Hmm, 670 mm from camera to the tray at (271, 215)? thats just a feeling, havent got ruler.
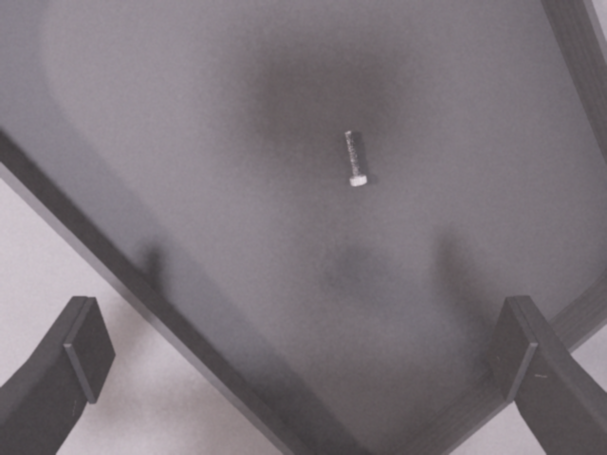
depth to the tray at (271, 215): 204 mm
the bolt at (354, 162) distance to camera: 202 mm
